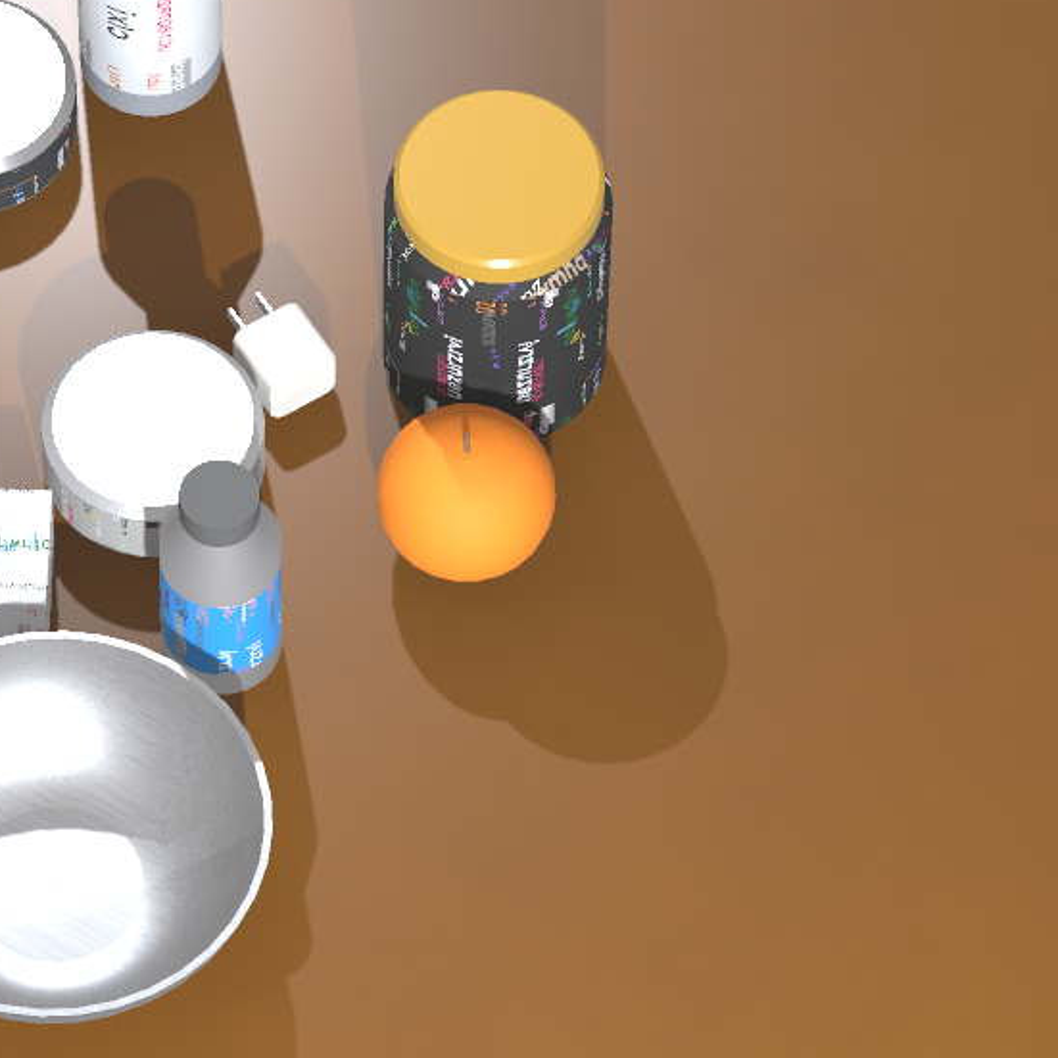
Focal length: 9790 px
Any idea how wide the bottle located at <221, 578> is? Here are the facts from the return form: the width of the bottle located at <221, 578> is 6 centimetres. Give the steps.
Actual size ≈ 6.0 cm (from the question)
No estimate is needed, so the answer is 6.0 cm.
